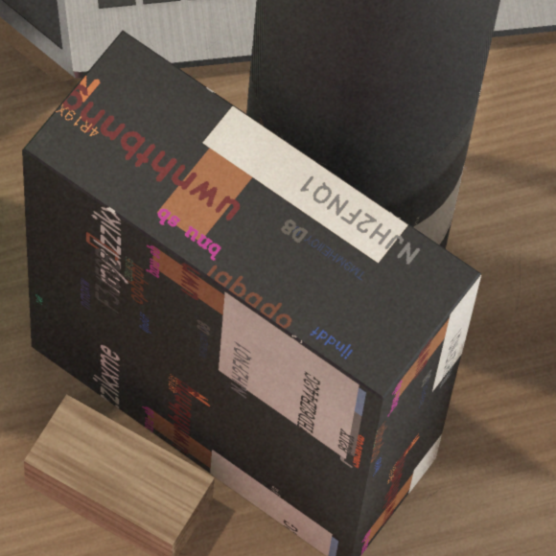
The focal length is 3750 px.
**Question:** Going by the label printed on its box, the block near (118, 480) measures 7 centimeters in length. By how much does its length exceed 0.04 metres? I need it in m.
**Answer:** 0.03 metres

